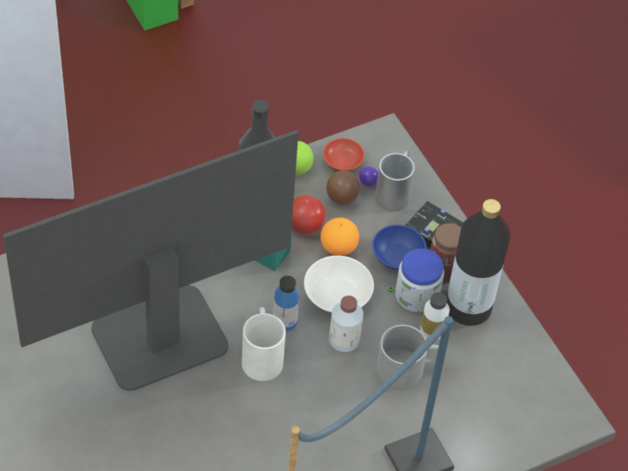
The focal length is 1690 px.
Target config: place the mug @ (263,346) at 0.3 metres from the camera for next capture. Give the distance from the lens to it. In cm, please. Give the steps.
Real size ~ 13.3 cm
Edges: (262, 380), (265, 310)
Size in the image = sqrt((265 - 262)**2 + (380 - 310)**2) = 70 px
Depth = focal length * real size / size in the image = 1690 * 13.3 / 70 = 321.1 cm
